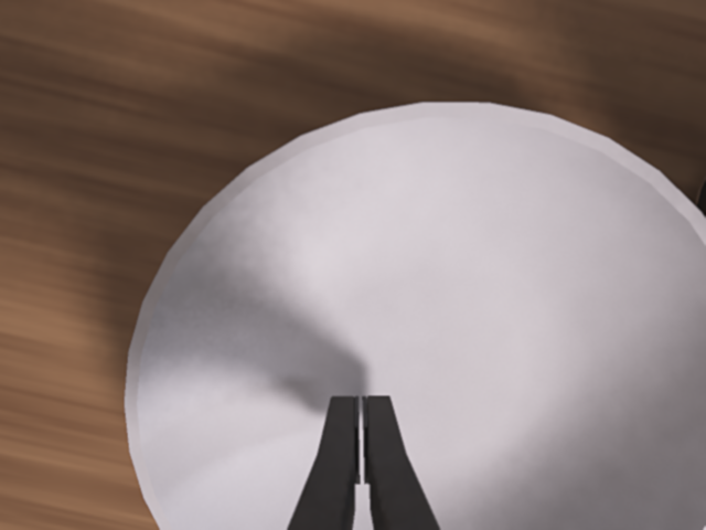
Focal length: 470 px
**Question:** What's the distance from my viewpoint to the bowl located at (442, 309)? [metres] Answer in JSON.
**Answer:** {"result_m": 0.142}

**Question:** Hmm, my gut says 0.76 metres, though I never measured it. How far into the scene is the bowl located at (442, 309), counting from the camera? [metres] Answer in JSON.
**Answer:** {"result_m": 0.142}

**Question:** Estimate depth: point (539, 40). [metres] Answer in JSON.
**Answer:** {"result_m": 0.129}

